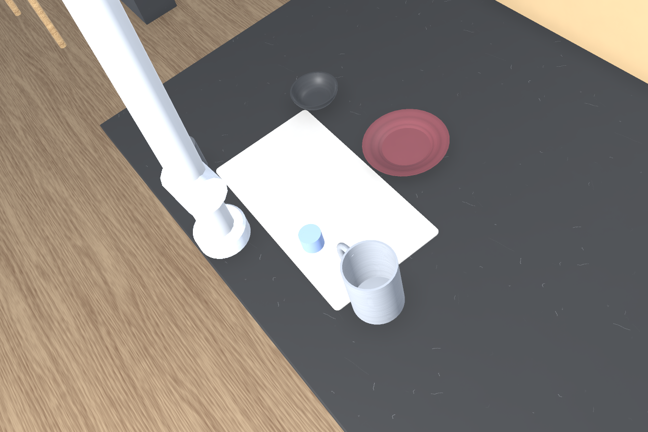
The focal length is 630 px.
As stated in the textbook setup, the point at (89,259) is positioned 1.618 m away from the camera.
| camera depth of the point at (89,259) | 1.618 m |
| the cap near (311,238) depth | 0.828 m |
